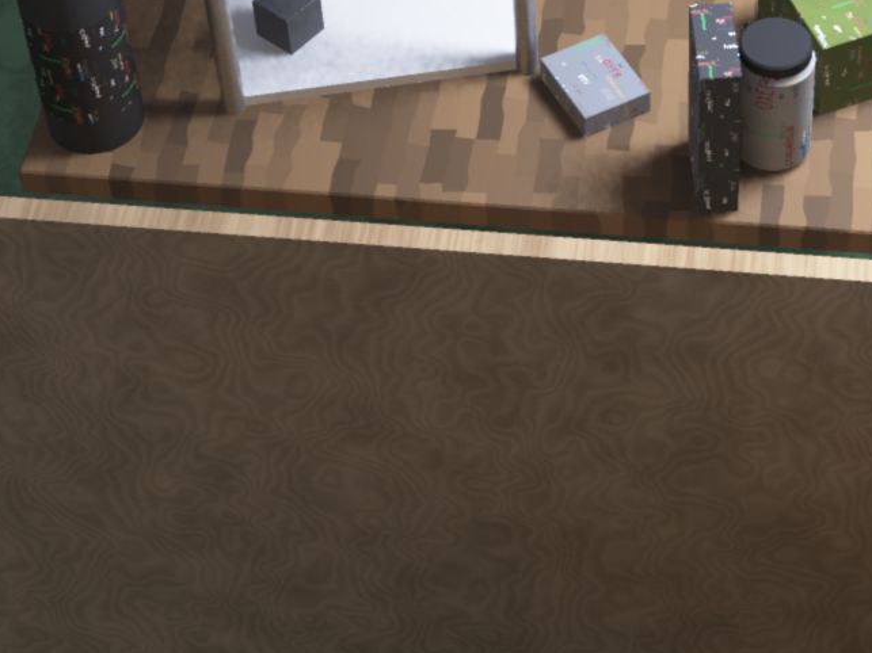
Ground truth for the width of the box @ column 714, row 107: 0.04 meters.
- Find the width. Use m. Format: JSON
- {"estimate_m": 0.04}
